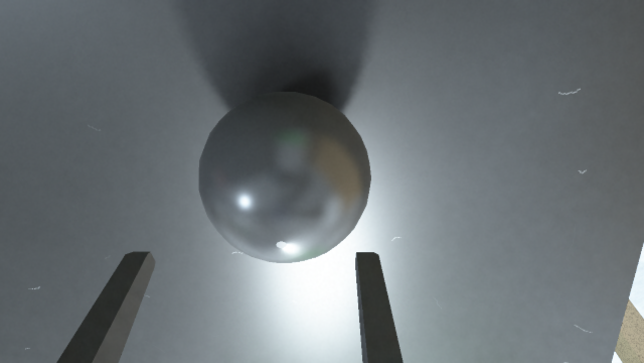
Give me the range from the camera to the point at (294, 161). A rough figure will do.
0.1 meters

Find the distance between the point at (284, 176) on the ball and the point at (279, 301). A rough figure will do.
0.19 meters

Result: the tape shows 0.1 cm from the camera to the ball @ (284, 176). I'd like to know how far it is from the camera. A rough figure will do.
About 0.1 meters, going by the photo. Is 0.1 cm a typo?

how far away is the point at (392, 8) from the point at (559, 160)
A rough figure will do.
0.12 meters

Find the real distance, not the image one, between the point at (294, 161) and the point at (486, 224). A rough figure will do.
0.16 meters

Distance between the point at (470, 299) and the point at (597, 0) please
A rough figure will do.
0.22 meters

